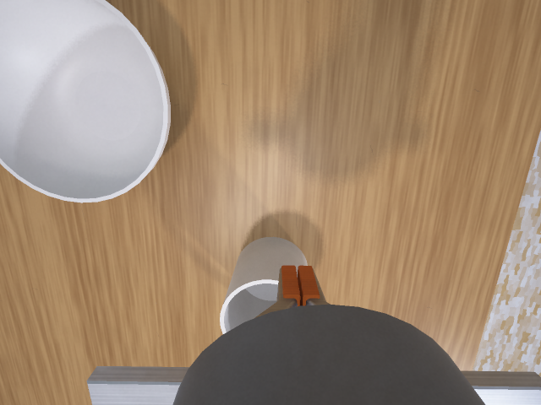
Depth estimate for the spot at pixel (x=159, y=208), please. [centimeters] Close to 26.5 centimetres.
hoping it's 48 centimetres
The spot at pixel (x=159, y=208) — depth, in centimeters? Roughly 26.5 centimetres.
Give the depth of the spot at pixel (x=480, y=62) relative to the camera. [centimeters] It's roughly 22 centimetres from the lens.
